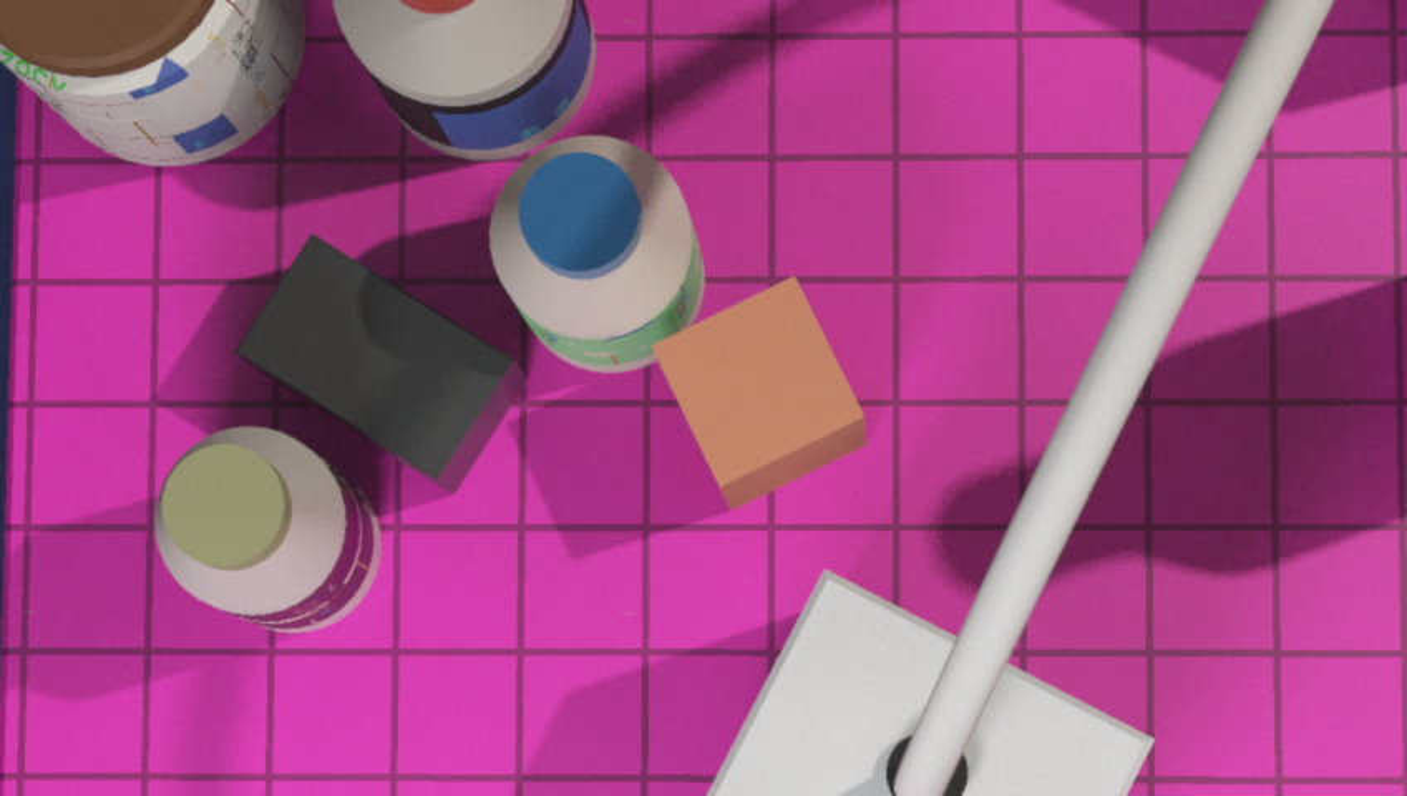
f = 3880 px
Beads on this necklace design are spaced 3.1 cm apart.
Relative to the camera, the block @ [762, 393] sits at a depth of 99.3 cm.
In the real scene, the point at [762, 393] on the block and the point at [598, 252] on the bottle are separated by 6.6 cm, point to point.
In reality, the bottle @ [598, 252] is 5 cm wide.
